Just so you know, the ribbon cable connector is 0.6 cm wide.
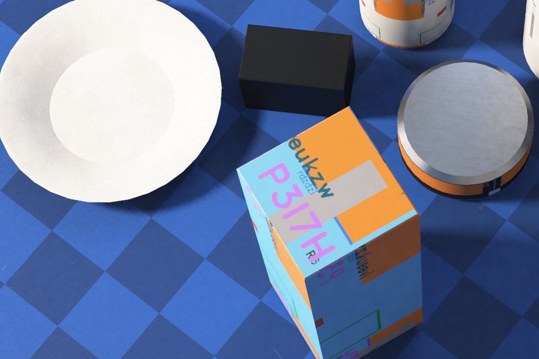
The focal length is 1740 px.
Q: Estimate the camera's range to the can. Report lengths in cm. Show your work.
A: Real size: about 8.4 cm
Edge pixels: (397, 124), (532, 134)
Size in the image = sqrt((532 - 397)^2 + (134 - 124)^2) = 135 px
Depth = focal length * real size / size in the image = 1740 * 8.4 / 135 = 108.3 cm
